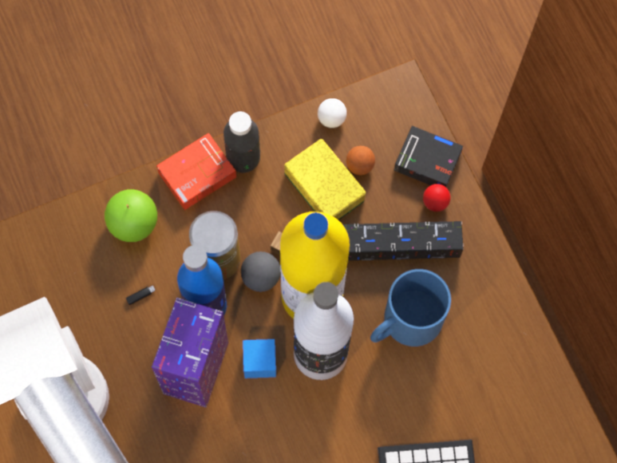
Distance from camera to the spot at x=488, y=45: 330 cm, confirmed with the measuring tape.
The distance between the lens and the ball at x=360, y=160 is 226 cm.
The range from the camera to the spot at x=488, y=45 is 330 cm.
